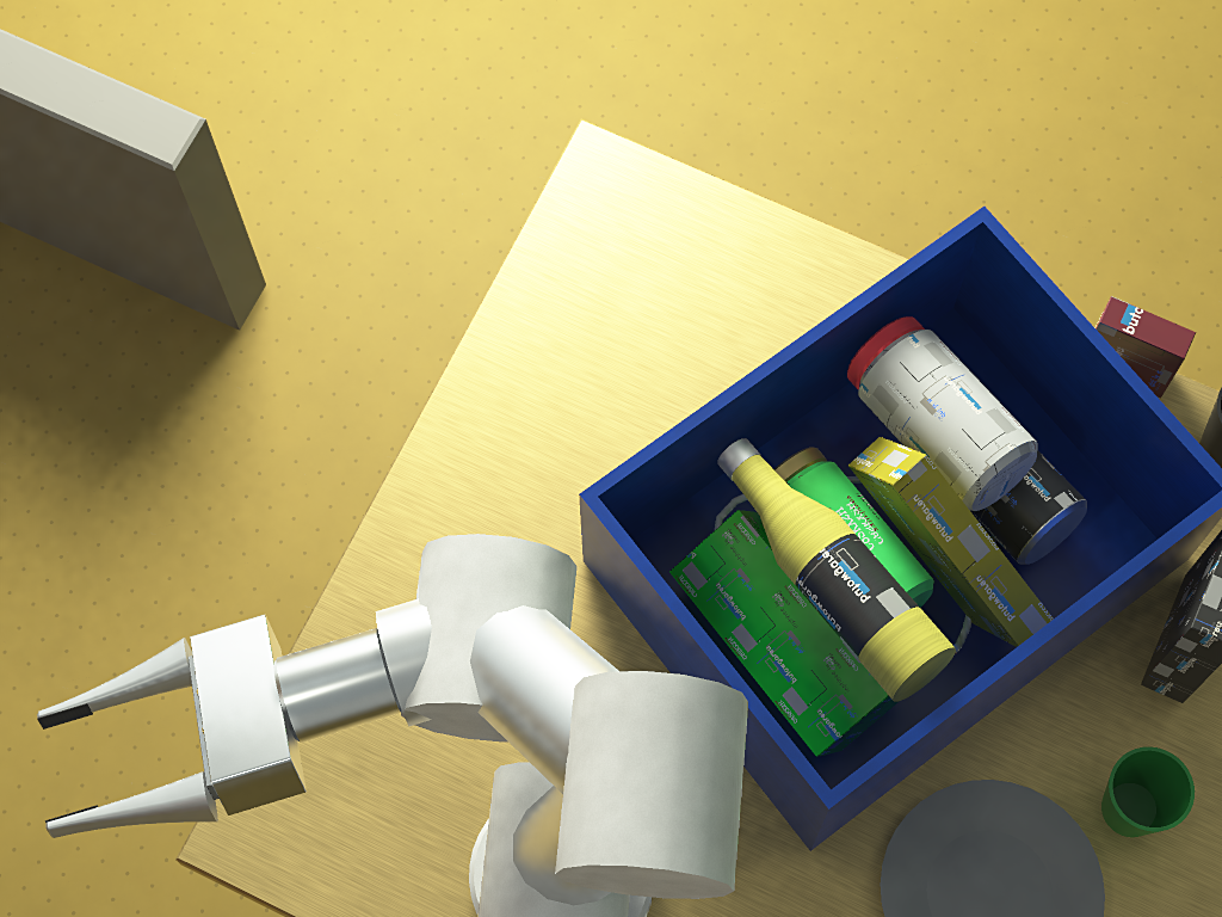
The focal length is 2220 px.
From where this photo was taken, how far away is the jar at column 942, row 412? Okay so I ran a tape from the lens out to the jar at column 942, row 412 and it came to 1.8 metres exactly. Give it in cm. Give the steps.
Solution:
Depth = 180.0 cm, as given
So the depth is 180.0 cm.
